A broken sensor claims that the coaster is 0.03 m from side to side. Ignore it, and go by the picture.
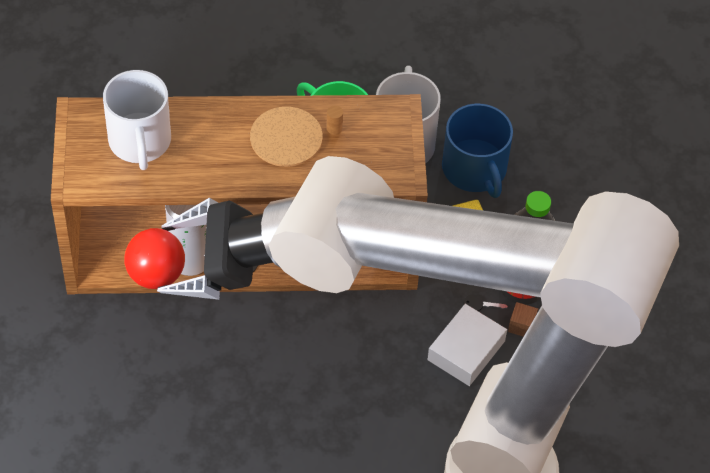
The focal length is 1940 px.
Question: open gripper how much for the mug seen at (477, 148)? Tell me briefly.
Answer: 0.09 m, roughly.

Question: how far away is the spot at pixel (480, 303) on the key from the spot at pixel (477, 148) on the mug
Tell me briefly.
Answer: The distance is about 0.25 m.

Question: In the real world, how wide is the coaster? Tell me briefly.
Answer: Something like 0.09 m.

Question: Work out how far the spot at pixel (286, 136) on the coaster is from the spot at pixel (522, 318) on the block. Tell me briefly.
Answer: Straight line: 0.38 m.

